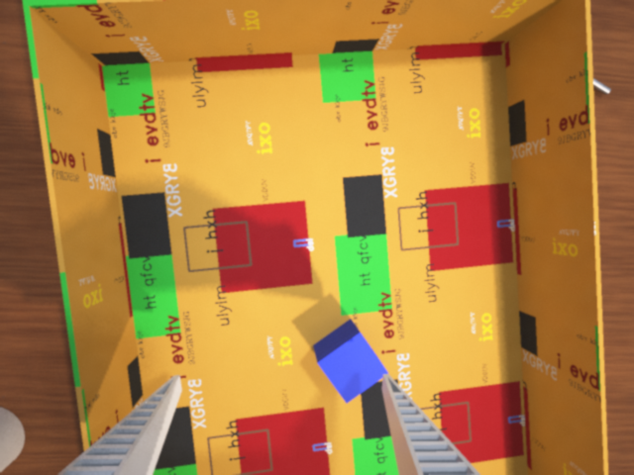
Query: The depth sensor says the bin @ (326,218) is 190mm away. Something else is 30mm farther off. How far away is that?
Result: 220mm
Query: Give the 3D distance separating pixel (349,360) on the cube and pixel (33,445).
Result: around 159mm
